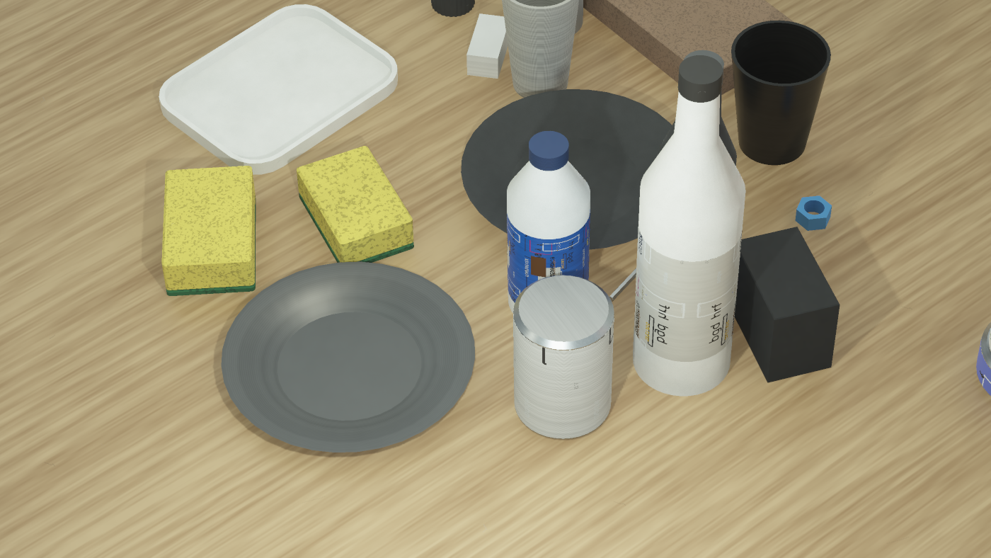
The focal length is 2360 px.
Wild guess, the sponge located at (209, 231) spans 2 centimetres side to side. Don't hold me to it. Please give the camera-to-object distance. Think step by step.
True span: about 7.4 cm
Edges: (163, 230), (255, 230)
Span in pixels = 255 - 163 = 92 px
Depth = focal length * true span / span in pixels = 2360 * 7.4 / 92 = 189.8 cm
